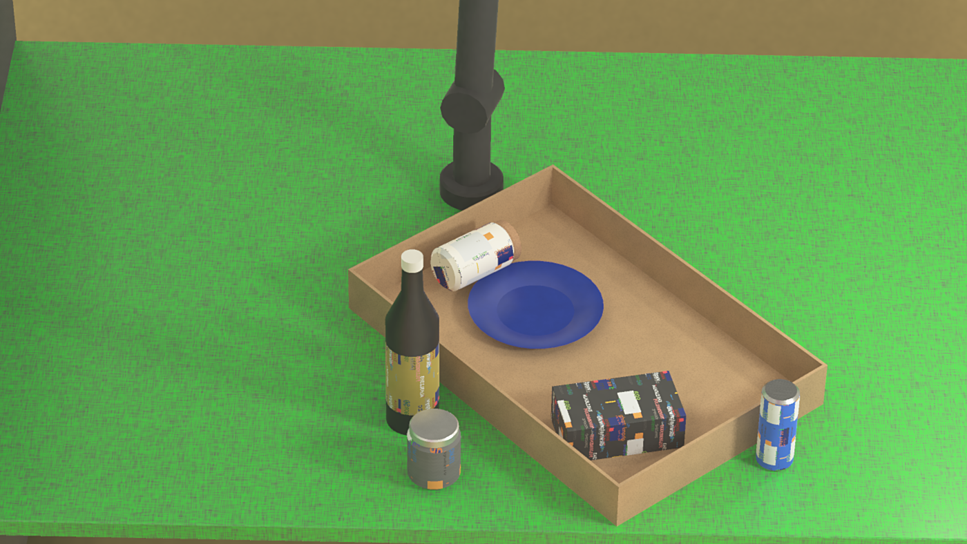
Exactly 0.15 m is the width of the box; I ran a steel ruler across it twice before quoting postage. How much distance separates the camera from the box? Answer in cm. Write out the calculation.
Actual span ≈ 15.0 cm, as given
Edge pixels: (613, 378), (623, 455)
Span in pixels = √((623 - 613)² + (455 - 378)²) = 78 px
Focal length ≈ 3260 px
Distance from the camera = focal length × actual span / span in pixels = 3260 × 15.0 / 78 = 626.9 cm
